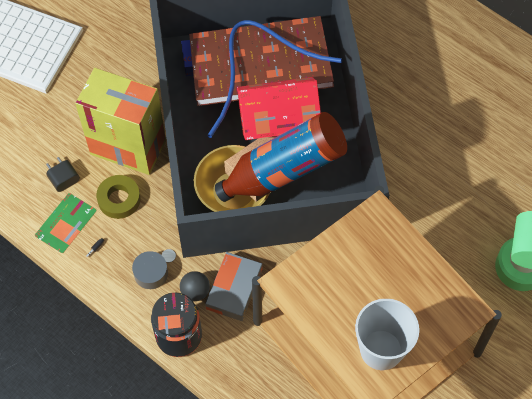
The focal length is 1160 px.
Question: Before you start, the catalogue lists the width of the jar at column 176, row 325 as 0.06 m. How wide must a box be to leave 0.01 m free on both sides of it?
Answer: 0.08 m

